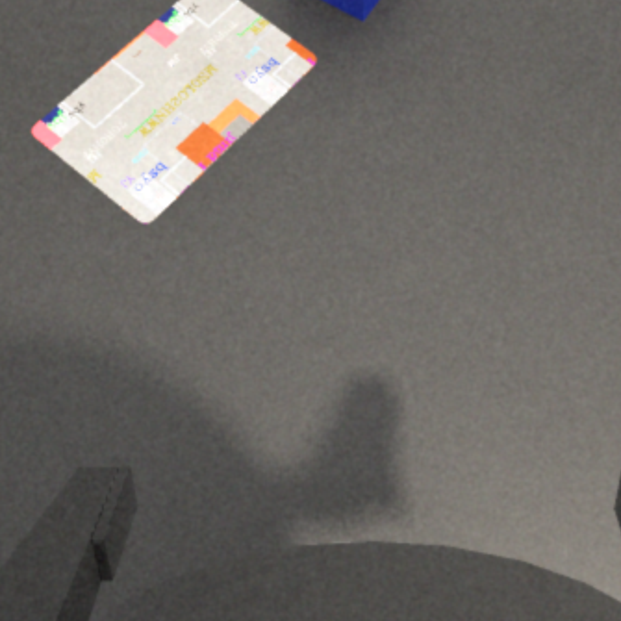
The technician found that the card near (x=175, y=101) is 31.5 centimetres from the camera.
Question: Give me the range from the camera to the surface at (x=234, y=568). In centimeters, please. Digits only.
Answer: 9

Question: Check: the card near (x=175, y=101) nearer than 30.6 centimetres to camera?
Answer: No.

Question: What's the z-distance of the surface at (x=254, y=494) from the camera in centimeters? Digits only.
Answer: 26.6

